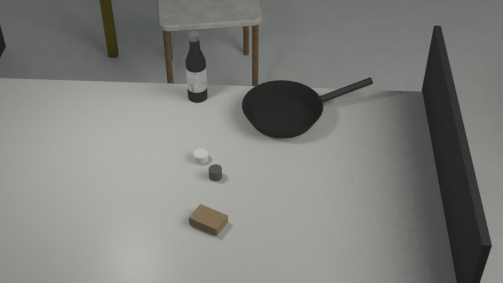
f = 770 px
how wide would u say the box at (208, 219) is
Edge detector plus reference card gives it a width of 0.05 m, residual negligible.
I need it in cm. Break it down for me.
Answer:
Actual size = 5.0 cm (from the question)
Answer: 5.0 cm
